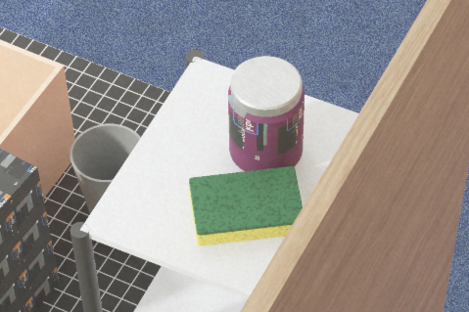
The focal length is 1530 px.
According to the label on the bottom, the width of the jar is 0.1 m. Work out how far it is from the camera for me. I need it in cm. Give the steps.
True span = 10.0 cm (as stated)
Opposite edges: (228, 113), (304, 113)
Span in pixels = 304 − 228 = 76 px
Depth = focal length × true span / span in pixels = 1530 × 10.0 / 76 = 201.3 cm
